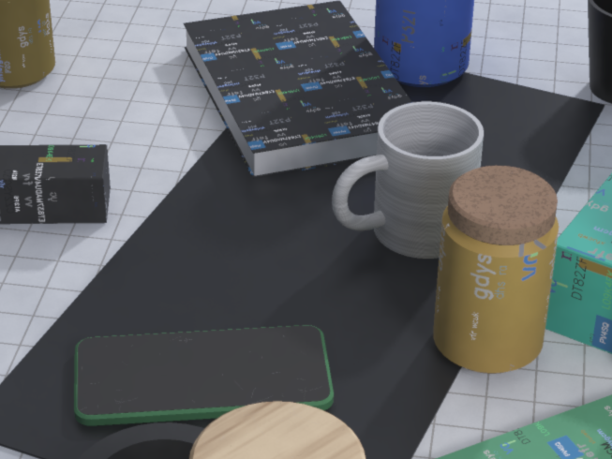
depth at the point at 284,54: 122.2 cm.
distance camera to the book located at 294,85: 118.6 cm.
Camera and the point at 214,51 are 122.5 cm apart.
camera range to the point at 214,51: 122.5 cm.
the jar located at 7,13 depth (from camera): 118 cm.
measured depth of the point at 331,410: 93.8 cm.
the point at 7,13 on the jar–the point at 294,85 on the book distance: 21.5 cm.
